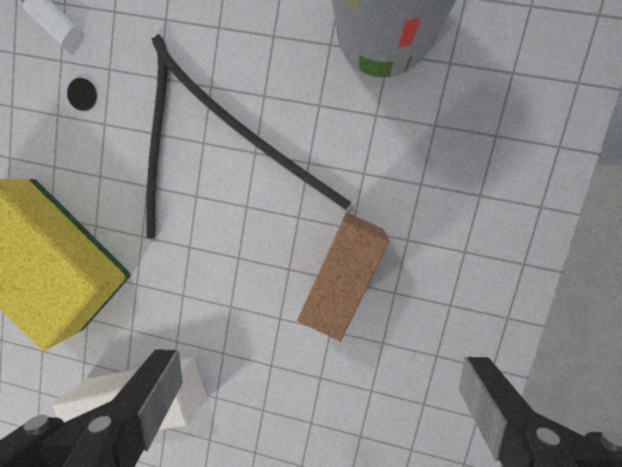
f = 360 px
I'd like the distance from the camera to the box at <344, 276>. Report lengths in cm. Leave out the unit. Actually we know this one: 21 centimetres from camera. 21
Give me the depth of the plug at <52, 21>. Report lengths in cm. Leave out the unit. 26
